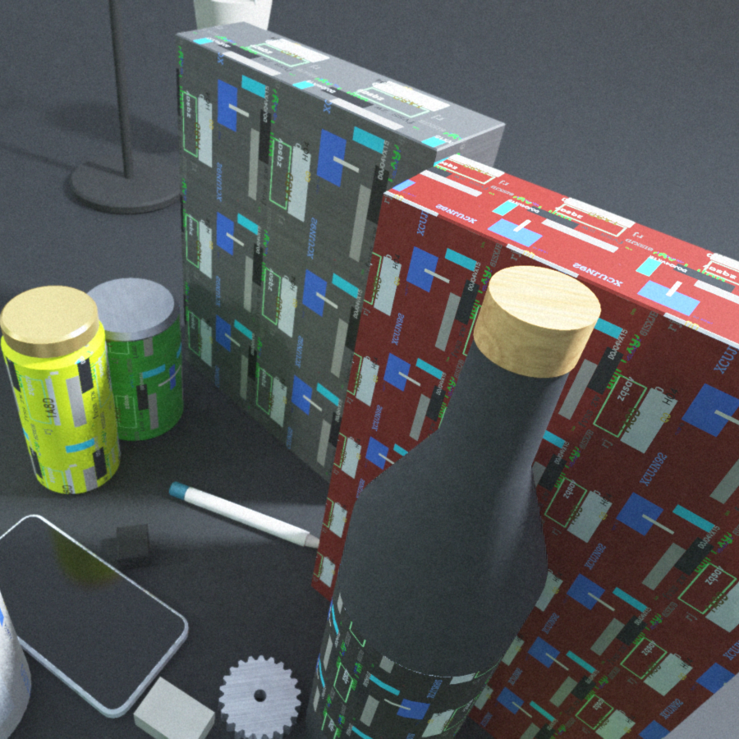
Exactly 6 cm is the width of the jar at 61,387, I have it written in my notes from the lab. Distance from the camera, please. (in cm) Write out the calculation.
Physical size ≈ 6.0 cm (your figure)
Edges: (16, 401), (109, 377)
Size in pixels = √((109 − 16)² + (401 − 377)²) = 96 px
Focal length ≈ 680 px
Depth = focal length × physical size ÷ size in pixels = 680 × 6.0 ÷ 96 = 42.5 cm
